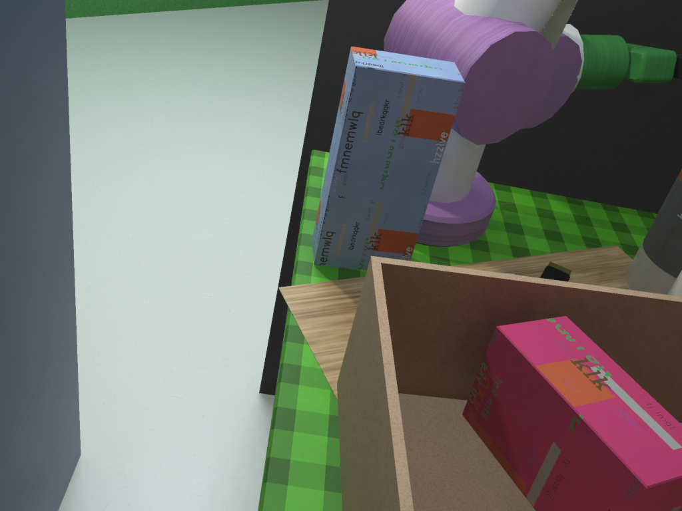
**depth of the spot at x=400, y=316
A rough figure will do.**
about 49 cm

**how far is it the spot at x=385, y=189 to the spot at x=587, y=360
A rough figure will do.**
about 24 cm

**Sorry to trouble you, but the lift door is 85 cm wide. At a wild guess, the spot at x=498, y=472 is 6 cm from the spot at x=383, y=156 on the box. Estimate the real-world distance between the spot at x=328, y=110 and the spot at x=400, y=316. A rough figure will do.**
about 58 cm

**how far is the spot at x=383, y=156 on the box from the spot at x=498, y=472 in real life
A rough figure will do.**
about 26 cm

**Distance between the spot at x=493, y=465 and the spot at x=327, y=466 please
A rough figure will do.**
about 12 cm

